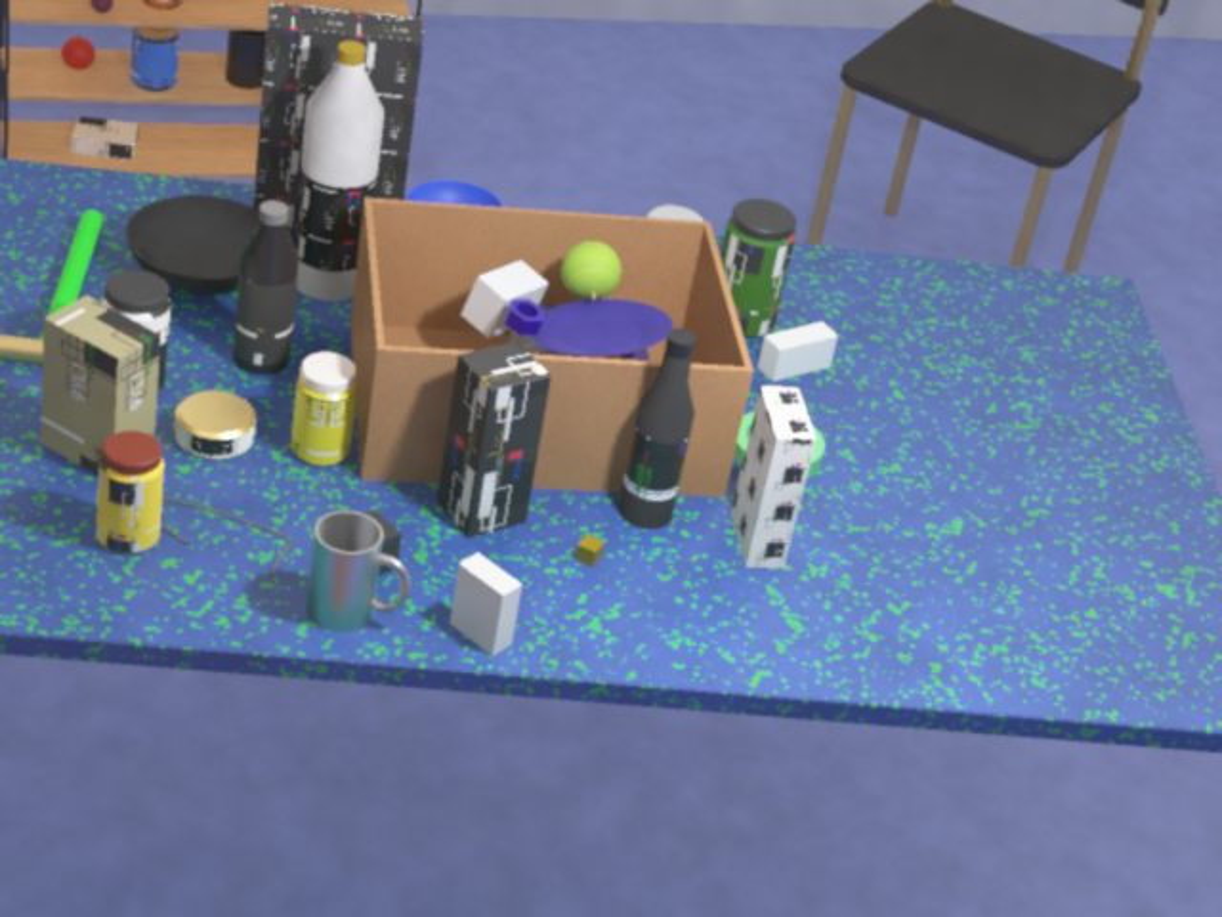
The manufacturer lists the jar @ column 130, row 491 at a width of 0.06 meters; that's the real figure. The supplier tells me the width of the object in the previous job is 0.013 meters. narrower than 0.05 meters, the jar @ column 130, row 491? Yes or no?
no

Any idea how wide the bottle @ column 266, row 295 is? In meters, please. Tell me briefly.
0.06 meters

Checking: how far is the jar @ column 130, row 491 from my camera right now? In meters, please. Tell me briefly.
2.37 meters from the camera.

